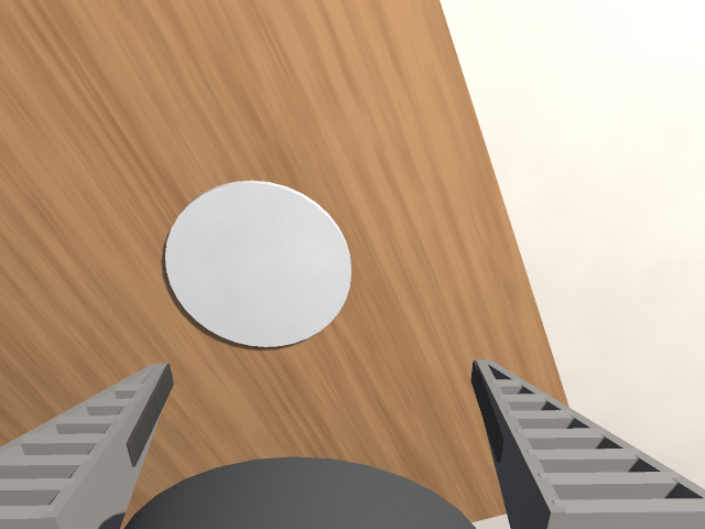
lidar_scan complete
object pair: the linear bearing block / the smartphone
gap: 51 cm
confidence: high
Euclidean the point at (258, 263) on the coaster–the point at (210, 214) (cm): 3.7
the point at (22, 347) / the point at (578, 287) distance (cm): 33.3
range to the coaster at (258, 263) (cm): 28.3
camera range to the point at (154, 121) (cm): 25.2
